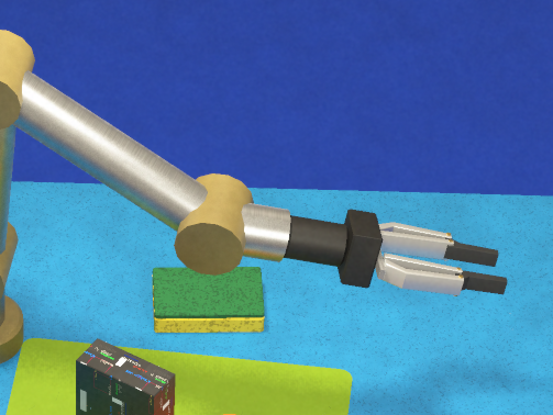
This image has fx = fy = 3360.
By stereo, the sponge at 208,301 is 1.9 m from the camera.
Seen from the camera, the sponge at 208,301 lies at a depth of 1.9 m.
